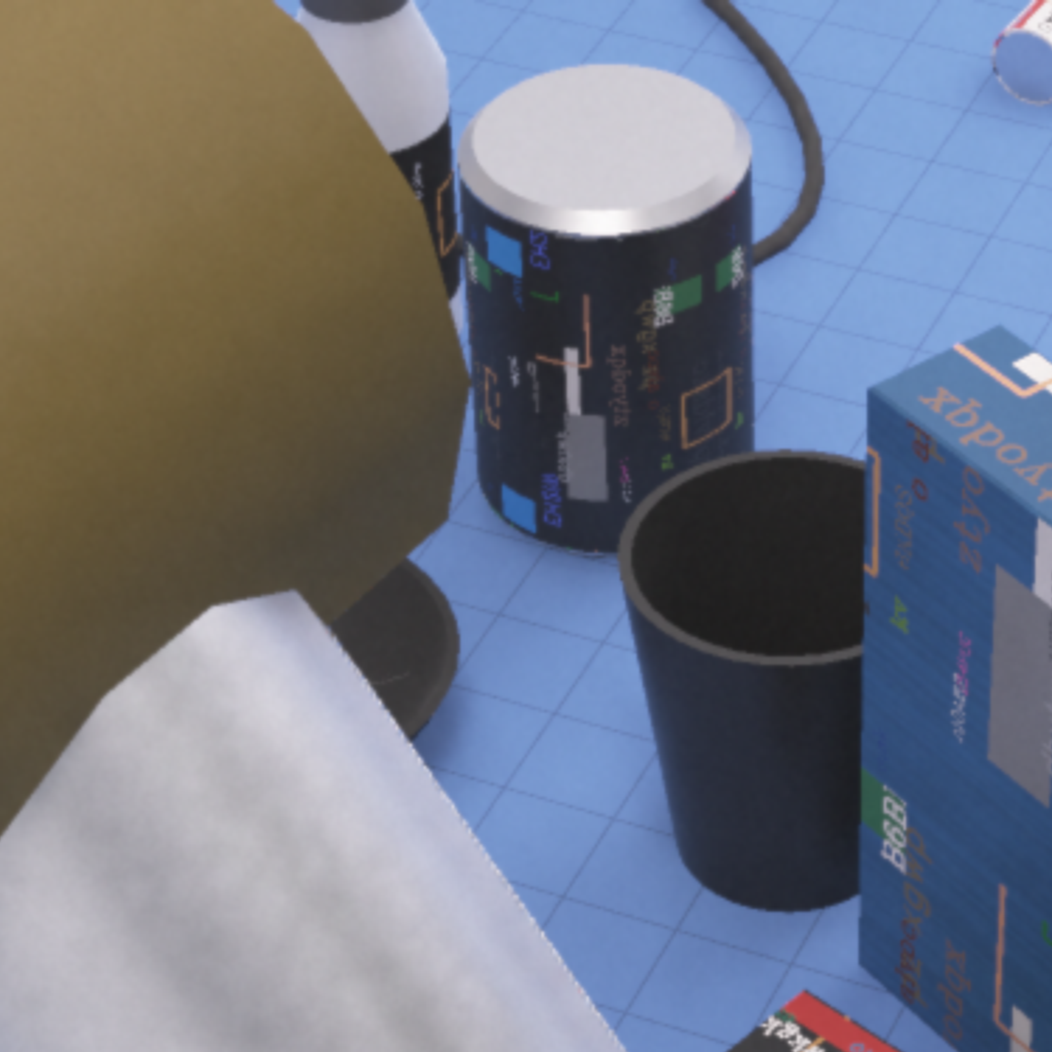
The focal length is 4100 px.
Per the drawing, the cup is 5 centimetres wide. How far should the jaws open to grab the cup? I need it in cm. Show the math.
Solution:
Actual span = 5.0 cm (from the question)
No estimate is needed, so the answer is 5.0 cm.
